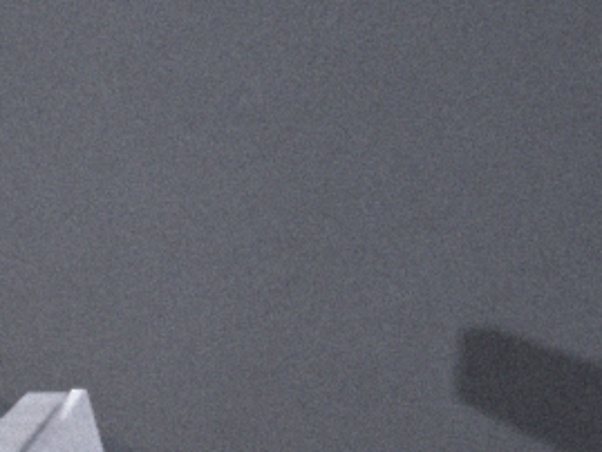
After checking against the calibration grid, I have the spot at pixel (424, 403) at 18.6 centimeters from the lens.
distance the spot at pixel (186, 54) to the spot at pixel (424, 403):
9.6 centimeters
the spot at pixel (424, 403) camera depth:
18.6 centimeters
